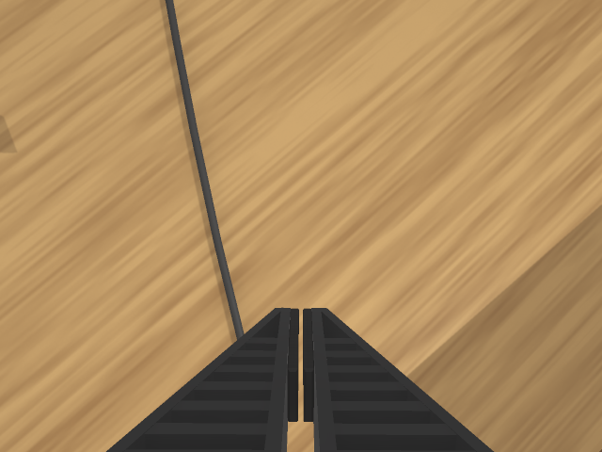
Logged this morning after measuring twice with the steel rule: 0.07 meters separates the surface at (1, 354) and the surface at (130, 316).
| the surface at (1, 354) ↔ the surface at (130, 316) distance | 0.07 meters. |
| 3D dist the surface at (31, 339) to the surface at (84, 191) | 0.086 meters. |
